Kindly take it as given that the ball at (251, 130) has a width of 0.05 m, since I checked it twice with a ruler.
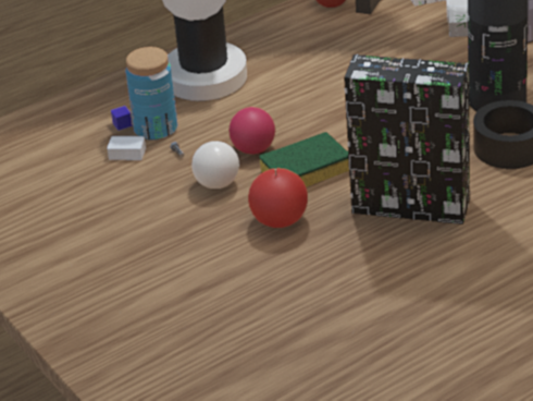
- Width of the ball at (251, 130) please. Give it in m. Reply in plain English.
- That's given as 0.05 m.
